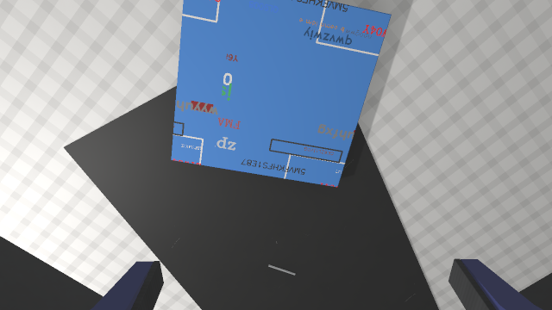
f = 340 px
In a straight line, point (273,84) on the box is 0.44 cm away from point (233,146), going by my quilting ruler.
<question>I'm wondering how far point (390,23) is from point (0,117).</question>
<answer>47.7 cm</answer>
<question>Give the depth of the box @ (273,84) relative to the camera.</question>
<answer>38.3 cm</answer>
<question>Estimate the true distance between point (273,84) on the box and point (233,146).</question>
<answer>Roughly 9.1 cm. The 0.44 cm figure must have the wrong number or unit.</answer>
